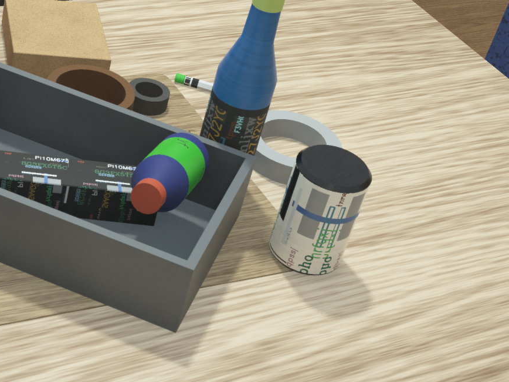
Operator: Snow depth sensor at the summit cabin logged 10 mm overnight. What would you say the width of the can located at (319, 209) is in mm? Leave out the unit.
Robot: 72
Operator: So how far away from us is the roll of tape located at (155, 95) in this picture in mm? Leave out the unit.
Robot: 1347
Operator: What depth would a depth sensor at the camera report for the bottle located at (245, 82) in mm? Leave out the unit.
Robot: 1131
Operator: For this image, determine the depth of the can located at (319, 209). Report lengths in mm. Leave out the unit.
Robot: 1098
